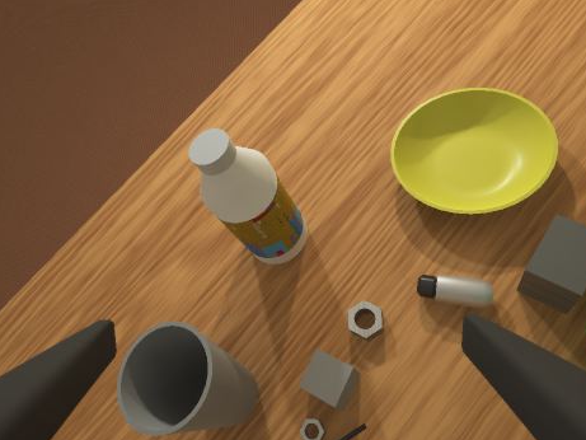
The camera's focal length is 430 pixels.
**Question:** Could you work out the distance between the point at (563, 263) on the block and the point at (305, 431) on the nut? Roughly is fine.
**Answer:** 21cm

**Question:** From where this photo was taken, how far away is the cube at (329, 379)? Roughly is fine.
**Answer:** 31cm

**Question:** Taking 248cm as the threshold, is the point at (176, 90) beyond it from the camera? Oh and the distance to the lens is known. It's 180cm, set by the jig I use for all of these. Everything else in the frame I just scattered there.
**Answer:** no

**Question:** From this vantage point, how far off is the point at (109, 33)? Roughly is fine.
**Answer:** 218cm

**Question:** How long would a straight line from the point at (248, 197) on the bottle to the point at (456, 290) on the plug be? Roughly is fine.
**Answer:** 17cm

